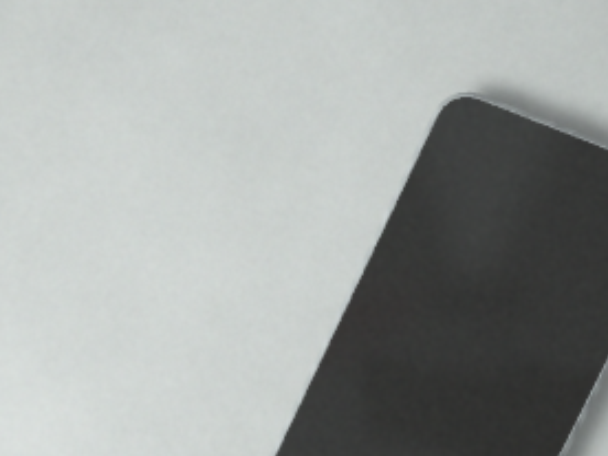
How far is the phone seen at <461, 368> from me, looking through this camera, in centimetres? 21.2cm
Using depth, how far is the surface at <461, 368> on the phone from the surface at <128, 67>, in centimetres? 15.5cm
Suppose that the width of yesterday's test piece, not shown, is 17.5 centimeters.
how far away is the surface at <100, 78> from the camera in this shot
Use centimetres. 25.9cm
